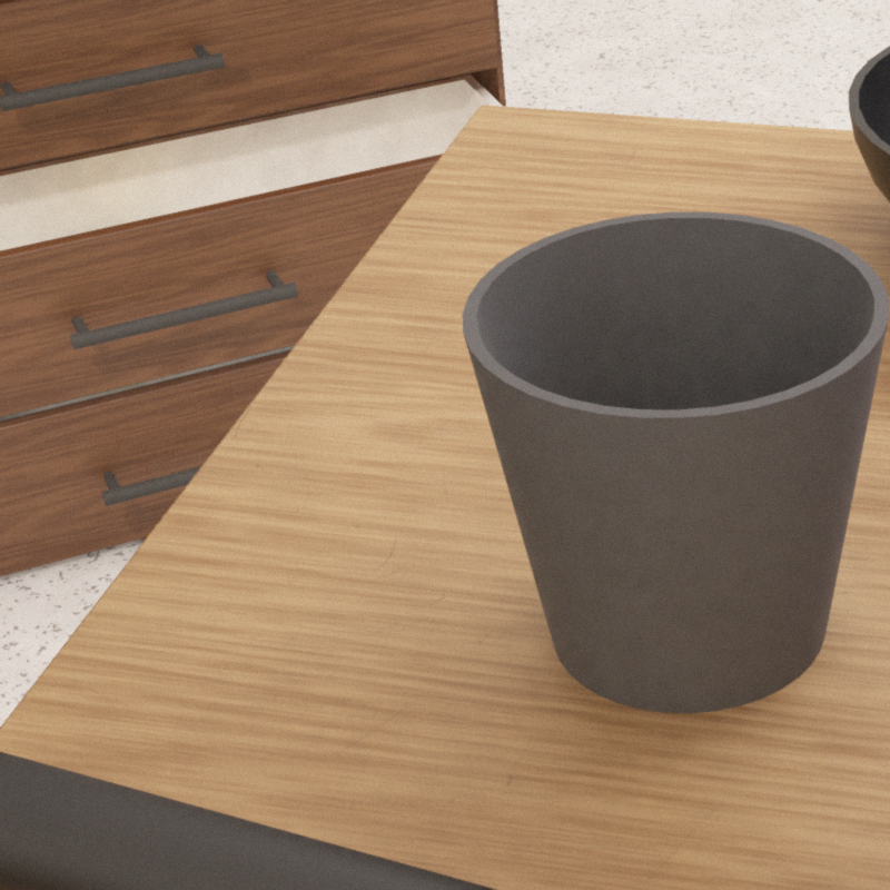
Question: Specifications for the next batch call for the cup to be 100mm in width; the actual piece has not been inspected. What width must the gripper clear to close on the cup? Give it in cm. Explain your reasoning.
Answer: Depth ≈ 47.3 cm
Endpoints: (489, 421), (852, 493)
Span in the image = √((852 - 489)² + (493 - 421)²) = 370 px
Focal length ≈ 2270 px
True span = depth · span in the image / focal length = 47.3 · 370 / 2270 = 7.7 cm
